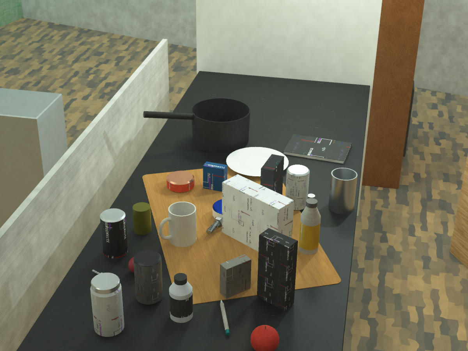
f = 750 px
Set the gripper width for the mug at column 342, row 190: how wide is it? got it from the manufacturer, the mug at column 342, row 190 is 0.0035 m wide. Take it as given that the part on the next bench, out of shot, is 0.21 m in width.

0.0035 m can't be right. It looks like about 0.07 m.

